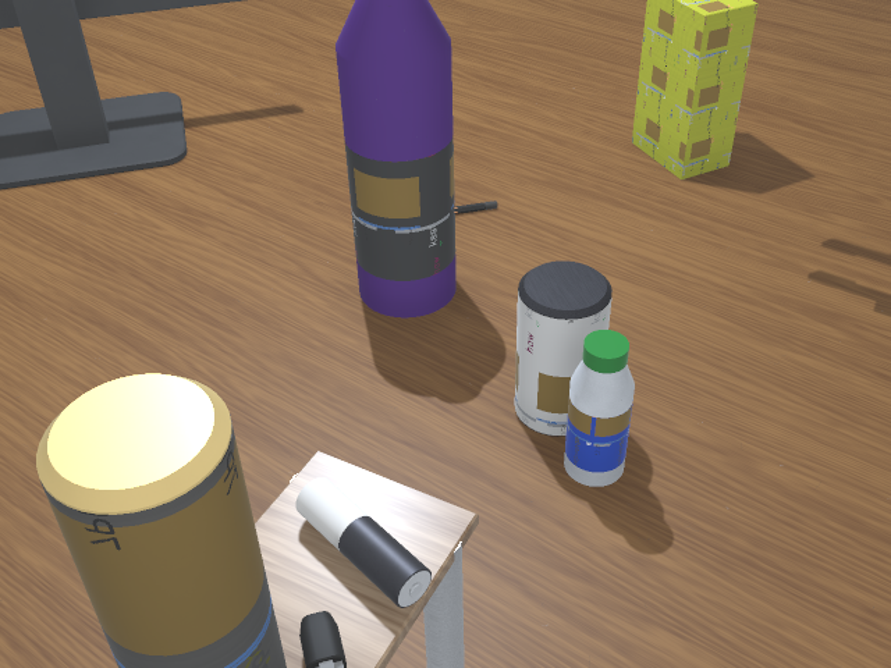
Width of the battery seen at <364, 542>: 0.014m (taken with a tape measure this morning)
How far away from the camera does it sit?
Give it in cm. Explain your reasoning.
True size = 1.4 cm (from the question)
Edges: (348, 557), (378, 525)
Size in the image = sqrt((378 - 348)**2 + (557 - 525)**2) = 44 px
Focal length ~ 990 px
Depth = focal length * true size / size in the image = 990 * 1.4 / 44 = 31.5 cm
